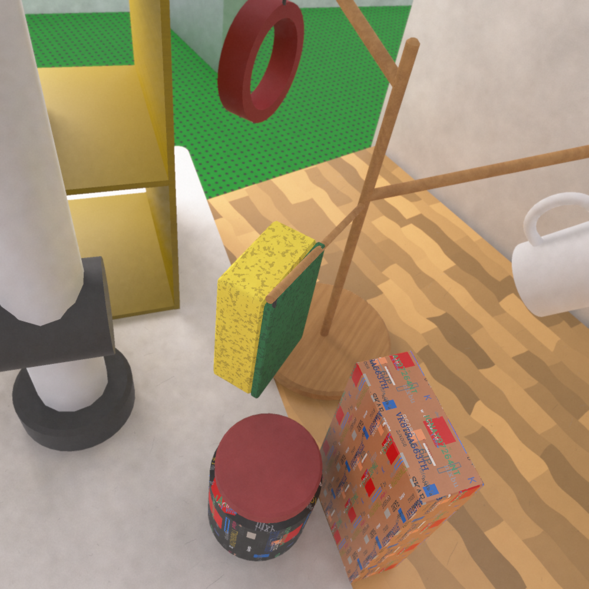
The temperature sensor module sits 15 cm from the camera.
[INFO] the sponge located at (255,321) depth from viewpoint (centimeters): 32.6
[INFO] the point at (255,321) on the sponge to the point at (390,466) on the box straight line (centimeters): 11.5
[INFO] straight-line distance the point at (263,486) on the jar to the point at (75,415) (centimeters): 17.7
